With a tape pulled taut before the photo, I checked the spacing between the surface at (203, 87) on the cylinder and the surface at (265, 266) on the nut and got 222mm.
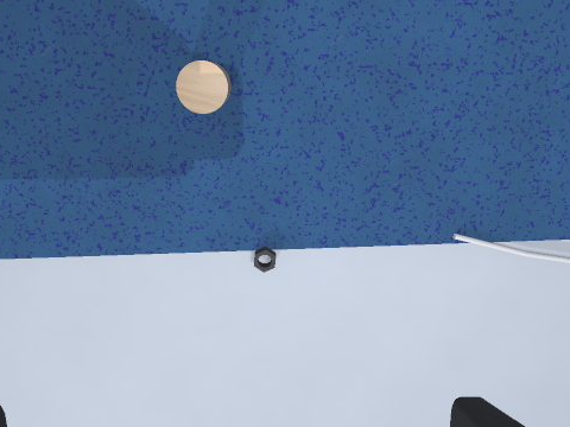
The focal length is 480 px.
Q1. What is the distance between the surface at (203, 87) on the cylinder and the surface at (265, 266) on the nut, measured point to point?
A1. 222mm

